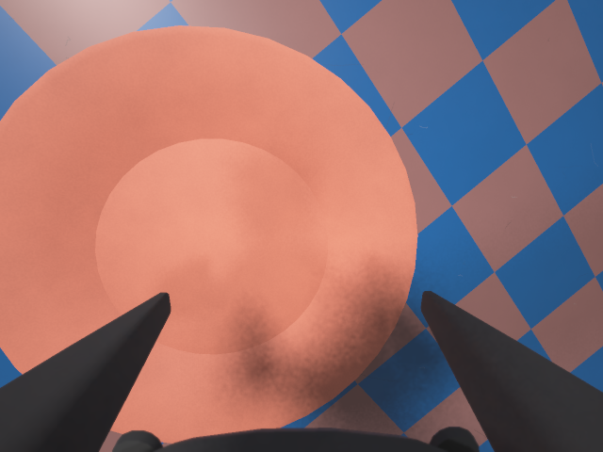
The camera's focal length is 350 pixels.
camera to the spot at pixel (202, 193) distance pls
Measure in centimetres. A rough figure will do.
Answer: ~16 centimeters
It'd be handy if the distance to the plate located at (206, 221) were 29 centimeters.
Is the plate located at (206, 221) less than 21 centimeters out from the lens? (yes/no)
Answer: yes
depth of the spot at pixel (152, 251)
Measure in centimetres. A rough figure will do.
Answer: ~16 centimeters
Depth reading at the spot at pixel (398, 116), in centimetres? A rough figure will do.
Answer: ~17 centimeters
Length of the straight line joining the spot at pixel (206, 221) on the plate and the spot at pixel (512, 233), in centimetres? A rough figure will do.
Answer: ~17 centimeters
